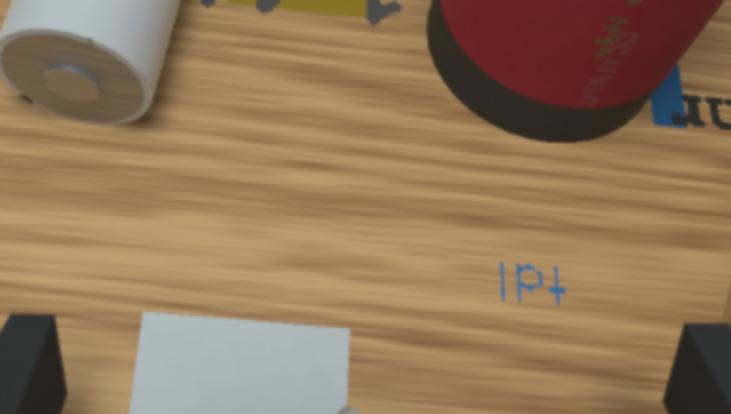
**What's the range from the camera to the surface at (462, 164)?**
8.5 inches

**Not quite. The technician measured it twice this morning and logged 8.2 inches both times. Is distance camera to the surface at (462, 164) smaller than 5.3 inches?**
no

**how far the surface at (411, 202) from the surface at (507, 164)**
1 inch

